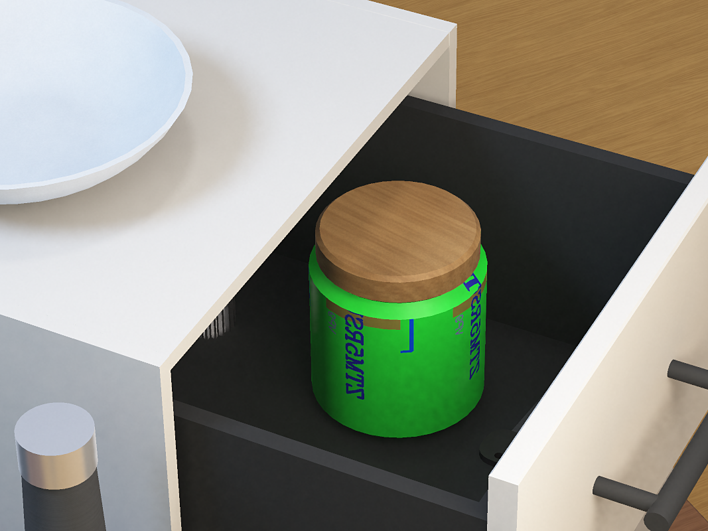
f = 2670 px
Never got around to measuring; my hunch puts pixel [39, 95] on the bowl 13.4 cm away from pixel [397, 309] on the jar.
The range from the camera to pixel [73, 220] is 109.4 cm.
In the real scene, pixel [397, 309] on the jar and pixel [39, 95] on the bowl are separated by 18.1 cm, point to point.
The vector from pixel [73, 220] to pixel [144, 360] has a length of 9.6 cm.
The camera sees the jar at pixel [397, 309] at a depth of 115.5 cm.
